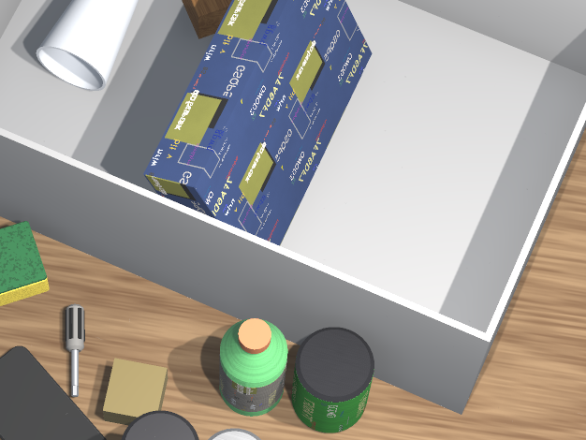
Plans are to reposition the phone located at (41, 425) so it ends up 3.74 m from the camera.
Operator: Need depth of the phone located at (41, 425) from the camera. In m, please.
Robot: 2.02
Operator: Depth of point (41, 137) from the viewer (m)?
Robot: 2.14
